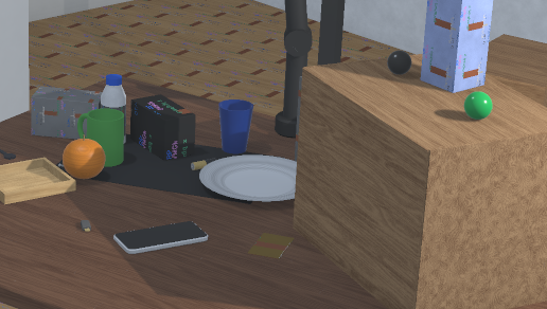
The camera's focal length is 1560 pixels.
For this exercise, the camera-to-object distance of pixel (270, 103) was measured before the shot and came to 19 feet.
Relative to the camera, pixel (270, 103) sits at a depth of 19 feet.
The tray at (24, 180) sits 9.1 feet from the camera.
